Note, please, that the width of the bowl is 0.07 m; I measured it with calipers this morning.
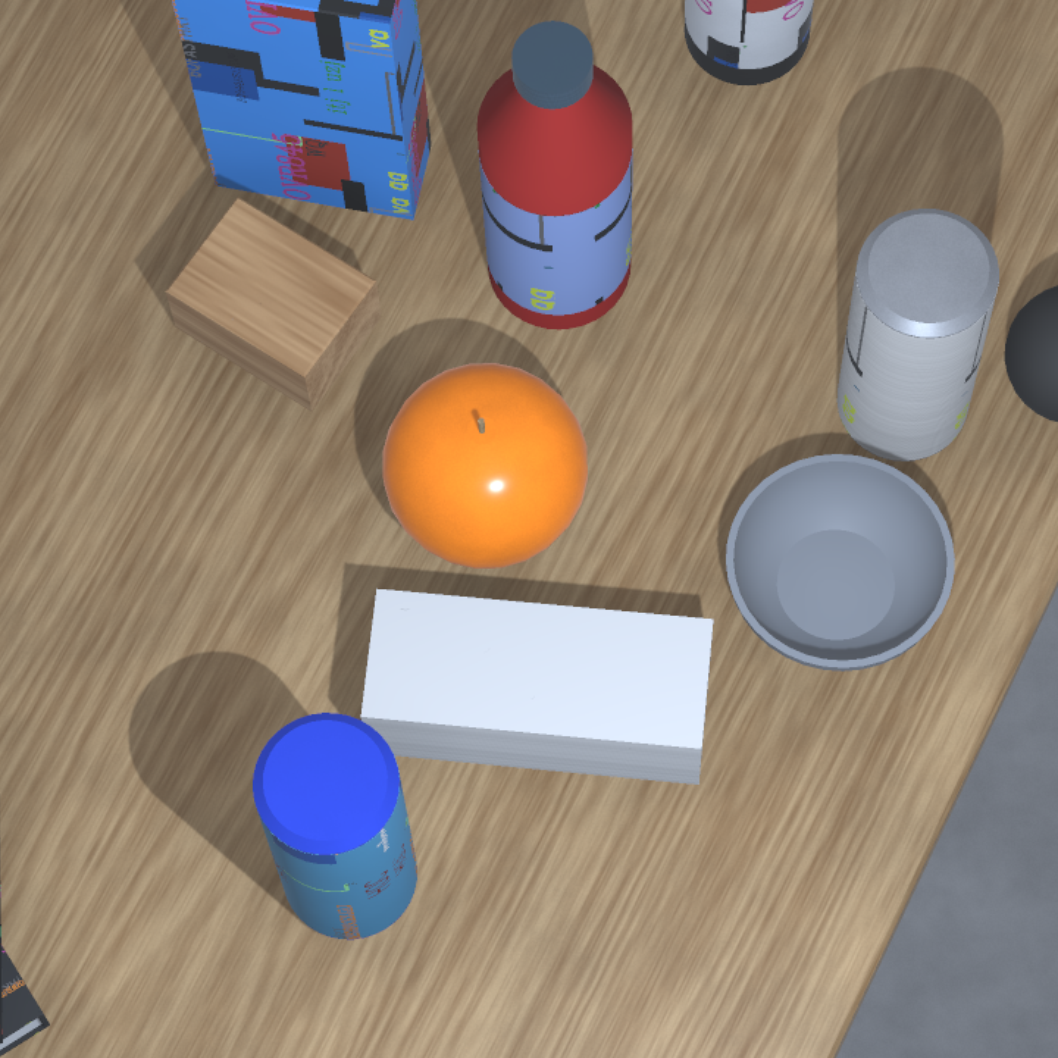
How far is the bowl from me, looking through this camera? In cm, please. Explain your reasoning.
Real size ~ 7.0 cm (from the question)
Edges: (761, 483), (918, 640)
Size in the image = sqrt((918 - 761)**2 + (640 - 483)**2) = 222 px
Focal length ~ 3610 px
Distance = focal length * real size / size in the image = 3610 * 7.0 / 222 = 113.8 cm
